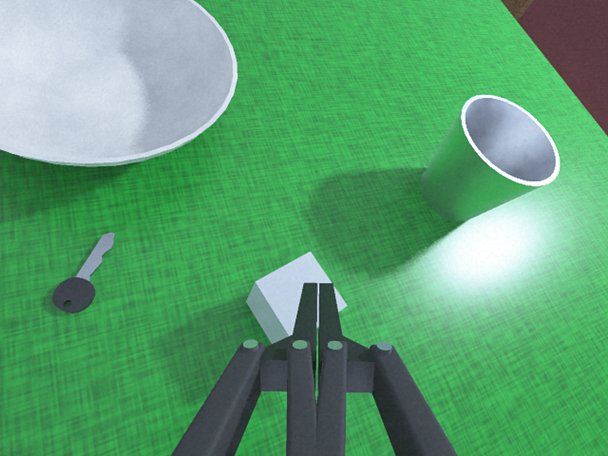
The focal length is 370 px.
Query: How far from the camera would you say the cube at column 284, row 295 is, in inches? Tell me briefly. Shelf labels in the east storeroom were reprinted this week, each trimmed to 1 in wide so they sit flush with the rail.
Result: 8.1 in from the camera.
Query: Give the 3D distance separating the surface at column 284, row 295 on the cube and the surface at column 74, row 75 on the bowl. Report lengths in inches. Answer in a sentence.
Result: I'd say 8.9 in.
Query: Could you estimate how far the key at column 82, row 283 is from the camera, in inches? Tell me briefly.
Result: Somewhere near 8.5 in.
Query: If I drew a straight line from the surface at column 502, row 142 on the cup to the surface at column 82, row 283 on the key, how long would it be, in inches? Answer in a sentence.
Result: I'd say 12.7 in.
